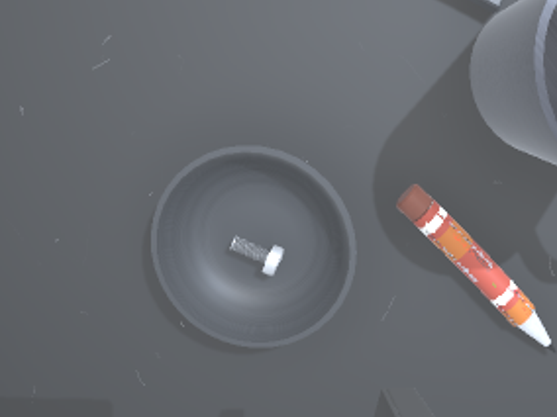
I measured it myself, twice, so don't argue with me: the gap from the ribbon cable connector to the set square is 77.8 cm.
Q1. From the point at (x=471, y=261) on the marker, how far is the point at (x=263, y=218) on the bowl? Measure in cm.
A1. 10.7 cm

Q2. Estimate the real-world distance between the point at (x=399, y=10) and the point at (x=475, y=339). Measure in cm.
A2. 17.3 cm

